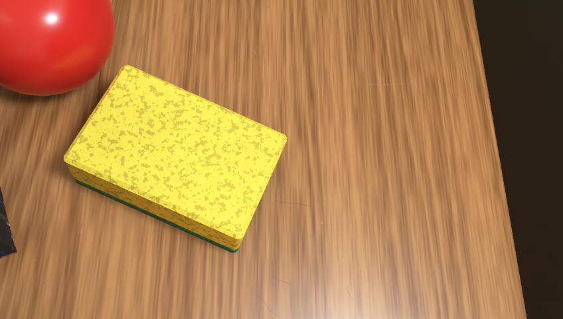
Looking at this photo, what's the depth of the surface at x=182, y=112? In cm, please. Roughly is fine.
25

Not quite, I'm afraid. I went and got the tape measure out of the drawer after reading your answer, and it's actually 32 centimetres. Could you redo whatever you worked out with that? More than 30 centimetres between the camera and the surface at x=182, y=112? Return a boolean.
True

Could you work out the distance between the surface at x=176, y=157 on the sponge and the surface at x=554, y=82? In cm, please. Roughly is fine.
49

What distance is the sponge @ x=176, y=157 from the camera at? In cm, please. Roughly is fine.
31

